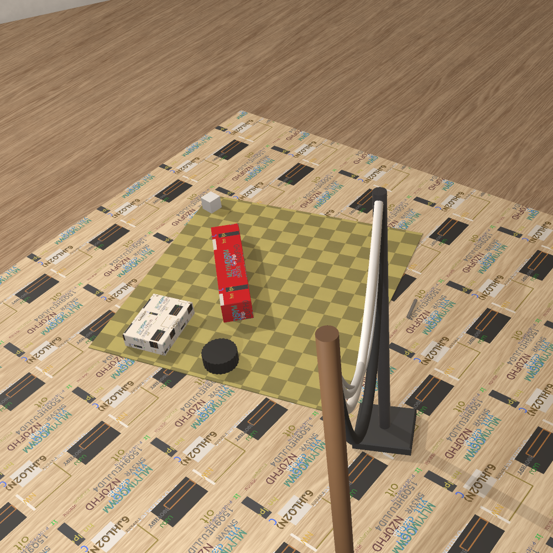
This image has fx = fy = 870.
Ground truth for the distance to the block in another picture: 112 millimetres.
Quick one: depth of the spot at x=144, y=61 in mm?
3481 millimetres
